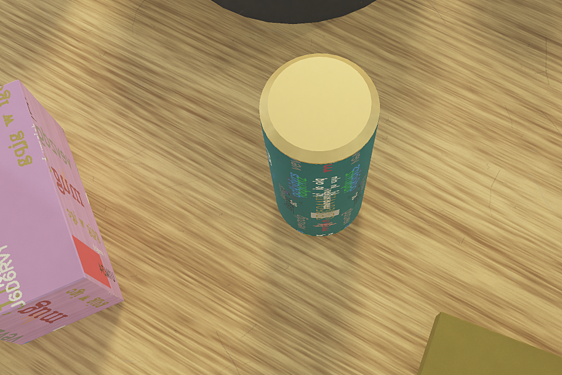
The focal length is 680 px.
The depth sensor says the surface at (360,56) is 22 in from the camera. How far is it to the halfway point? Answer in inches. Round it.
11 in
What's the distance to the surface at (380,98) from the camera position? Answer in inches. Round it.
approximately 21 in
